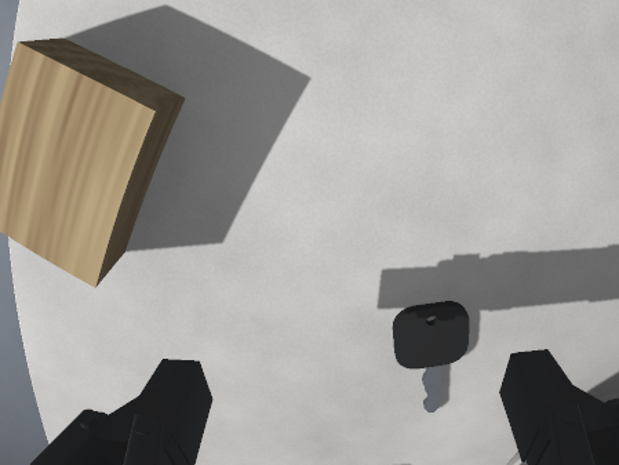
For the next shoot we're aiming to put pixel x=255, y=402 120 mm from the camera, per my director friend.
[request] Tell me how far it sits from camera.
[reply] 159 mm.
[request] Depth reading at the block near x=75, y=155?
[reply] 97 mm.
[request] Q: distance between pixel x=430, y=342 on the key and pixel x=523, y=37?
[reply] 102 mm.
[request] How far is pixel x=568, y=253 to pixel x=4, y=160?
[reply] 176 mm.
